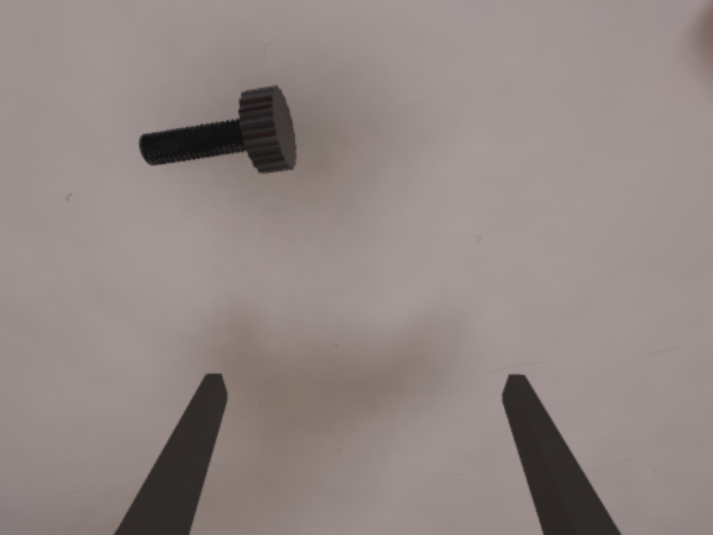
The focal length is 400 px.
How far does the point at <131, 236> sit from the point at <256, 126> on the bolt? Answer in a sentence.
It's about 8.3 cm.
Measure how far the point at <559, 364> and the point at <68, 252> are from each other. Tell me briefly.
Roughly 22.8 cm.
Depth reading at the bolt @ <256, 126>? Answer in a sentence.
I'd say 10.9 cm.
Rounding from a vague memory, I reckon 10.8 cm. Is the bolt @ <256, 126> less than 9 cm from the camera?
No
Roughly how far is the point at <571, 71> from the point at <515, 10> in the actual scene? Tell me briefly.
Somewhere around 2.5 cm.
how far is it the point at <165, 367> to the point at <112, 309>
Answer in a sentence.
It comes to 4.2 cm.
